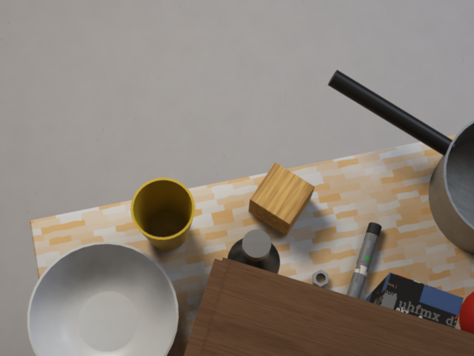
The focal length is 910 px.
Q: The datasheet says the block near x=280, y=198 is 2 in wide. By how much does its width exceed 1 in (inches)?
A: 1 in.
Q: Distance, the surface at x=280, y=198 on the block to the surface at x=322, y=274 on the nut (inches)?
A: Approximately 3.6 in.
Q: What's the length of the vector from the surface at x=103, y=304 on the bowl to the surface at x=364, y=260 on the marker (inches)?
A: Approximately 10.7 in.
